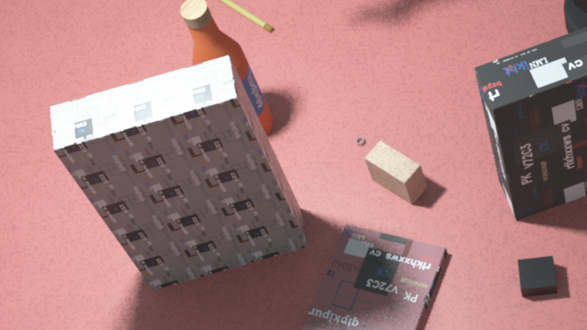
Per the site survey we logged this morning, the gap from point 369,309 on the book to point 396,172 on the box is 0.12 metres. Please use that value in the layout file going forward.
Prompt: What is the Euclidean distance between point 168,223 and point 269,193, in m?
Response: roughly 0.09 metres

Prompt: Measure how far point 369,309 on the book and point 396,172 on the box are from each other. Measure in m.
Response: 0.12 metres

